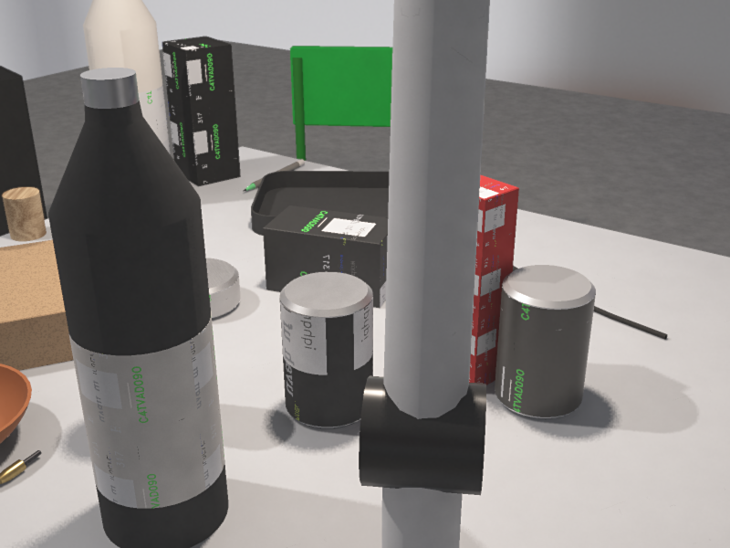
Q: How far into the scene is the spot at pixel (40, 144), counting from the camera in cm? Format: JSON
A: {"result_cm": 444}
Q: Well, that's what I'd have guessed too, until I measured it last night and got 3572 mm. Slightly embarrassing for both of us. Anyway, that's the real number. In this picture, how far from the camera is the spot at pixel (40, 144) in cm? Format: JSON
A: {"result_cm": 357.2}
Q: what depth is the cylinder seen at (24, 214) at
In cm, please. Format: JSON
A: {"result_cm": 83.2}
